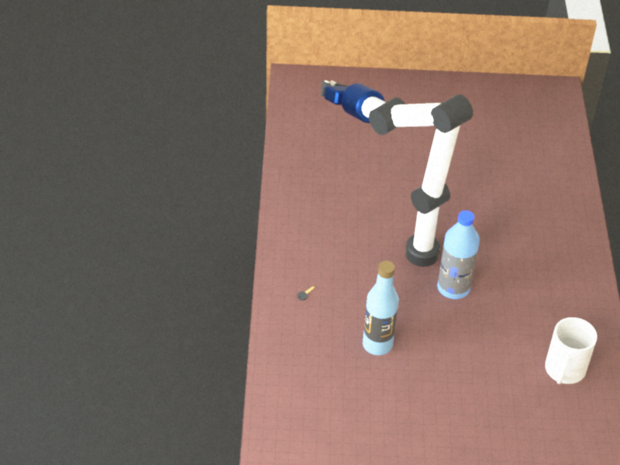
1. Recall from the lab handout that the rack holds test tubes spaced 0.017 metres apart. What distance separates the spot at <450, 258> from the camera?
2.53 metres
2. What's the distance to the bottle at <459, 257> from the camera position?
2.52 metres
